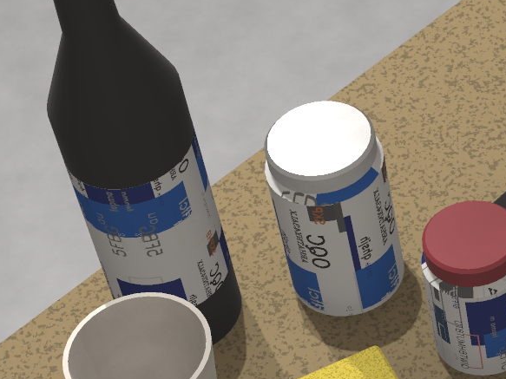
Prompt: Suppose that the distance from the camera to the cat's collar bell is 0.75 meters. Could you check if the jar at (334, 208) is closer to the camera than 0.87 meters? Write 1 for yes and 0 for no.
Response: 0

